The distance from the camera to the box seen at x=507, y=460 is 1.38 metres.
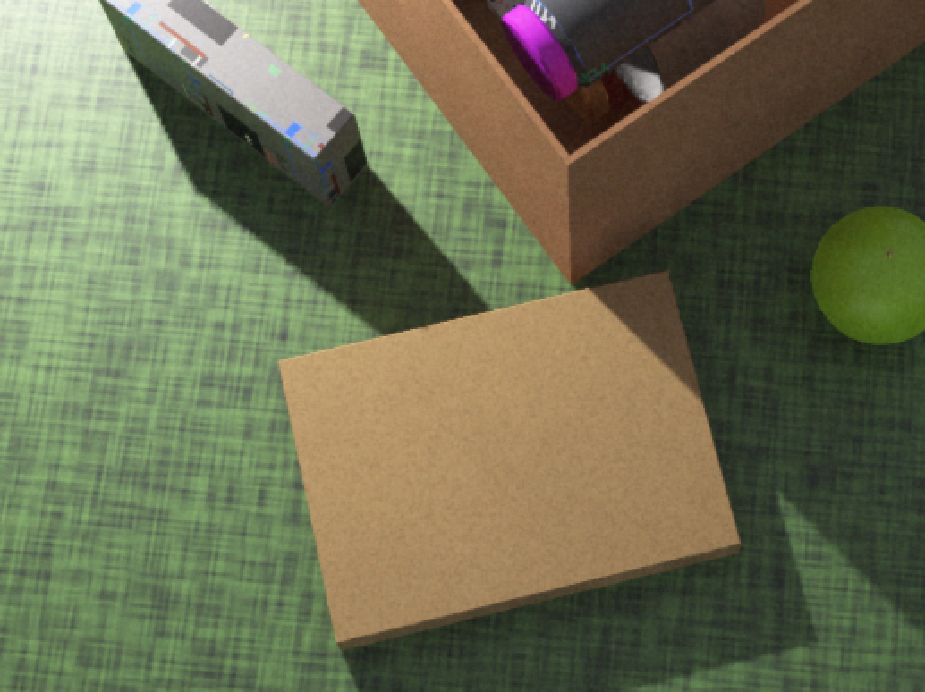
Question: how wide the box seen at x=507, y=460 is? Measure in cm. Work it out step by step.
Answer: Distance from the camera ≈ 138.0 cm, as given
Opposite edges: (308, 506), (704, 409)
Span in the image = √((704 - 308)² + (506 - 409)²) = 408 px
Focal length ≈ 2330 px
True span = distance from the camera · span in the image / focal length = 138.0 · 408 / 2330 = 24.2 cm
